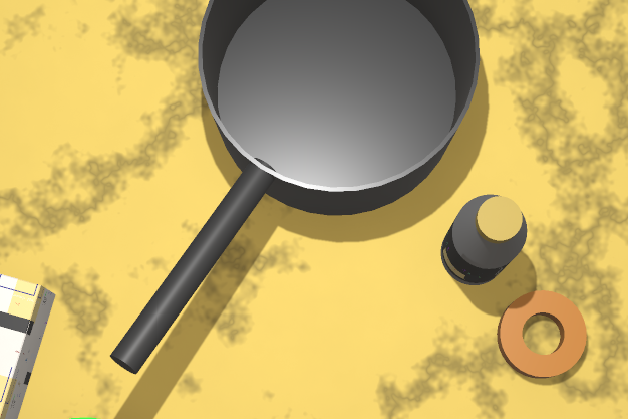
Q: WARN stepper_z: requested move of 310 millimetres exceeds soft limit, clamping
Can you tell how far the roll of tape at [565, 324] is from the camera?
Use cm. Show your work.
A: Actual span: about 6.7 cm
Opposite edges: (510, 365), (573, 303)
Span in the image = sqrt((573 - 510)^2 + (365 - 303)^2) = 88 px
Focal length: about 1400 px
Distance = focal length * actual span / span in the image = 1400 * 6.7 / 88 = 106.6 cm
